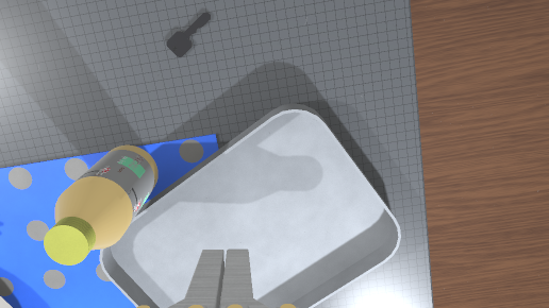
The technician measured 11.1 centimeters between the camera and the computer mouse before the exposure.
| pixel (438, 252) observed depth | 127 centimeters |
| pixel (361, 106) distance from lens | 41.7 centimeters |
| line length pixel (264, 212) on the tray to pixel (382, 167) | 12.3 centimeters |
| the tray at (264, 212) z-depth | 44.3 centimeters |
